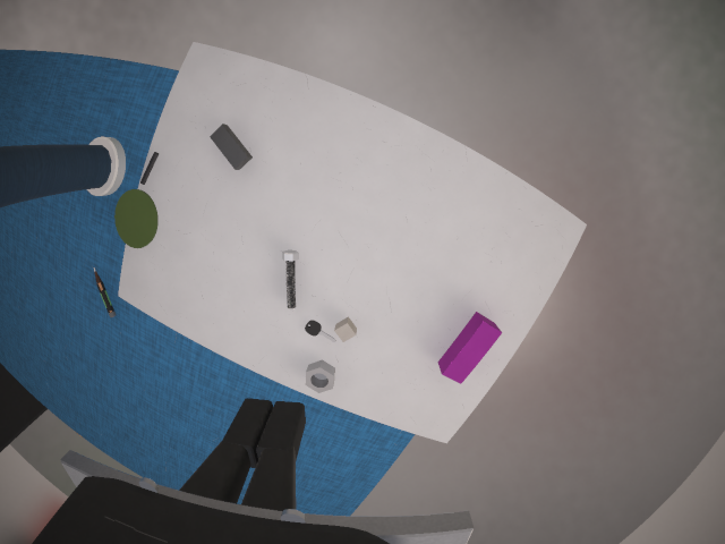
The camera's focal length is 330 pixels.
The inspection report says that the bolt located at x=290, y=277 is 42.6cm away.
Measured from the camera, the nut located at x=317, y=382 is 47.6cm away.
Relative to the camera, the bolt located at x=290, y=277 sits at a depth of 42.6cm.
